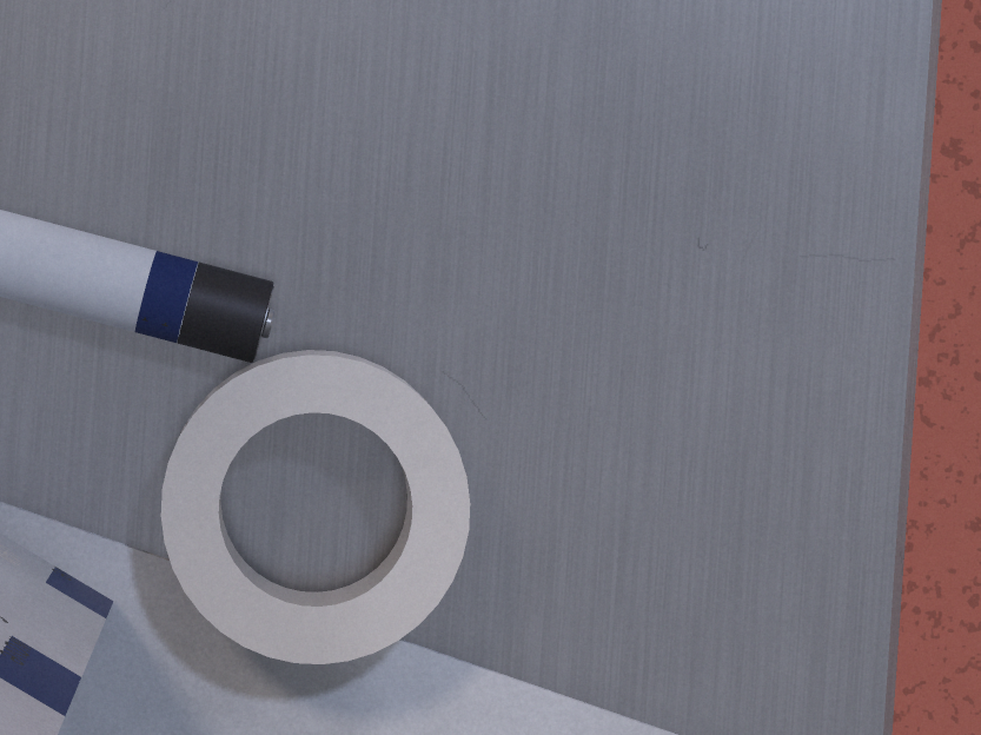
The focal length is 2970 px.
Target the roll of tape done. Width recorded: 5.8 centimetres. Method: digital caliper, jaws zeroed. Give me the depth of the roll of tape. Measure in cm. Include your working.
Actual size ~ 5.8 cm (given)
Edges: (205, 399), (424, 618)
Size in the image = sqrt((424 - 205)**2 + (618 - 399)**2) = 310 px
Distance = focal length * actual size / size in the image = 2970 * 5.8 / 310 = 55.6 cm
